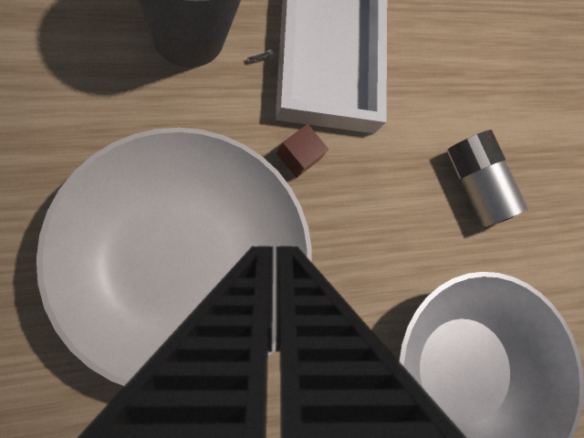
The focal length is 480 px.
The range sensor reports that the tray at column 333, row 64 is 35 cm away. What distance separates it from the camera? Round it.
It's 35 cm.
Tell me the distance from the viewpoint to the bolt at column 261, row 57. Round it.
34 cm from the camera.
